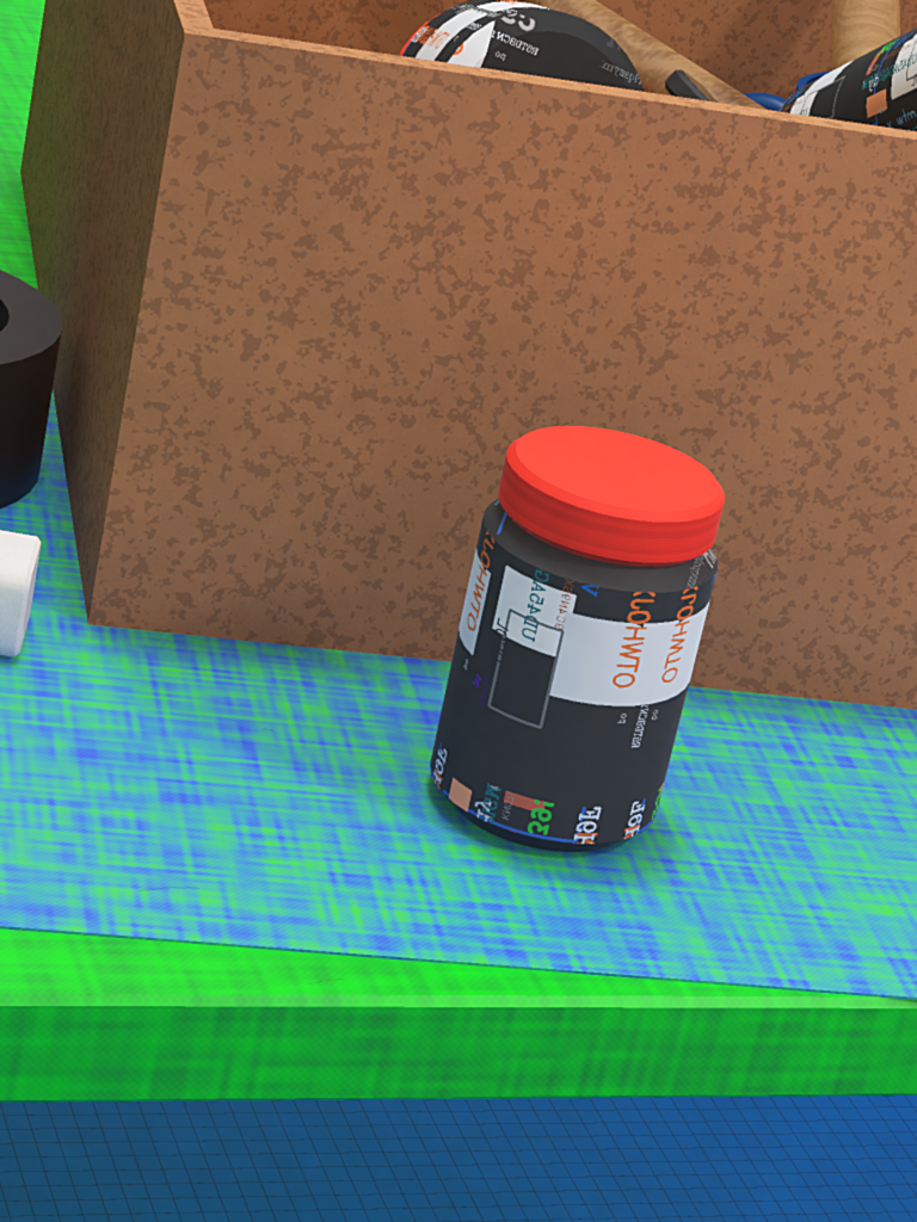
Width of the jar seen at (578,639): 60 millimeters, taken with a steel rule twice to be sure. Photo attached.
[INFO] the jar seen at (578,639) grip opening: 60 millimeters
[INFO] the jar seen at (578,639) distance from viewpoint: 805 millimeters
